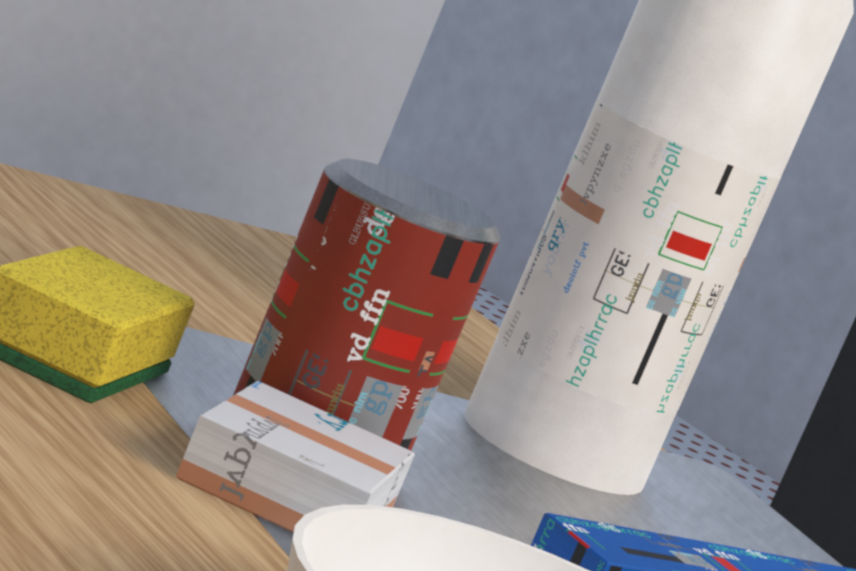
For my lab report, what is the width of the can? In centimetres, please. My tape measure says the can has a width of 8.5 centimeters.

8.5 centimeters

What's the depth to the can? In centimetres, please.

119.2 centimeters

